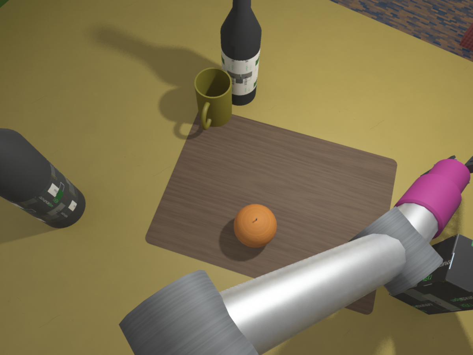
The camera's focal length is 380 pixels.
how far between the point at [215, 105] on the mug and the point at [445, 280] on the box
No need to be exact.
Around 49 cm, point to point.
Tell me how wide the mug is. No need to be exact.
Somewhere near 7 cm.
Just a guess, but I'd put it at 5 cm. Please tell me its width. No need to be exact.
It measures about 7 cm.
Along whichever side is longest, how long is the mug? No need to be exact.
Somewhere around 13 cm.
